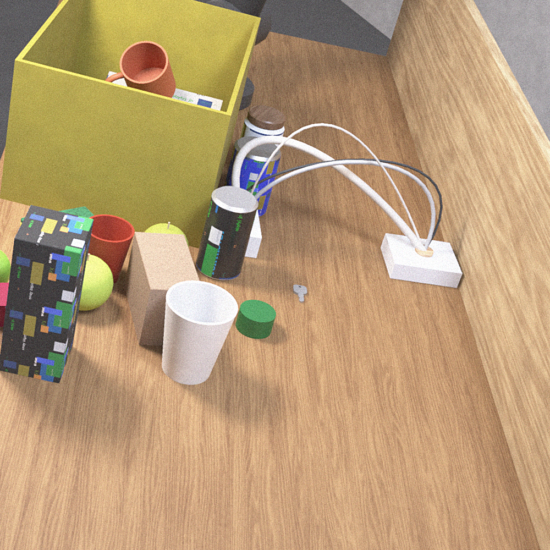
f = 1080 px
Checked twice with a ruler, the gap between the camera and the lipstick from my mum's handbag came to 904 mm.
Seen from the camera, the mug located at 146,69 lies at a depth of 1799 mm.
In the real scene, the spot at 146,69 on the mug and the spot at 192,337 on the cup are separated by 678 mm, point to point.
